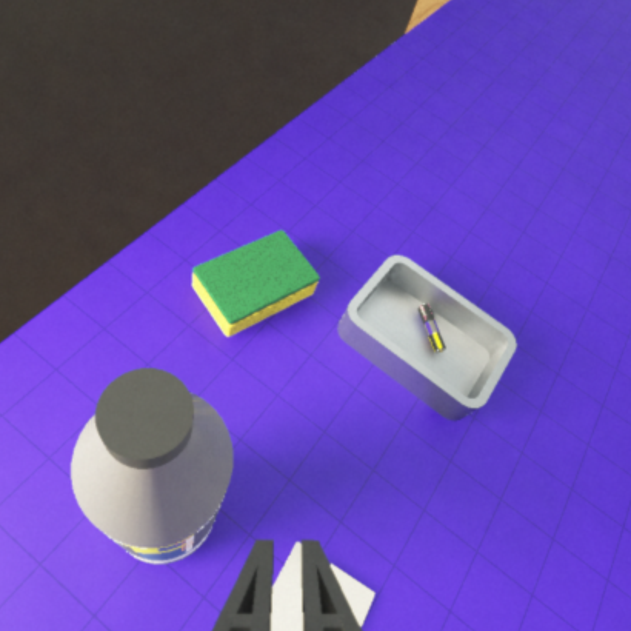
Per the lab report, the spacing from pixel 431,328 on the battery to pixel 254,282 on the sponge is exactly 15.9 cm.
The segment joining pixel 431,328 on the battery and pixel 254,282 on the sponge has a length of 15.9 cm.
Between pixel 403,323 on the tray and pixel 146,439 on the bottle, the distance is 32.1 cm.
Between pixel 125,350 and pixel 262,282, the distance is 11.9 cm.
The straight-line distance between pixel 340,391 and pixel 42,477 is 22.1 cm.
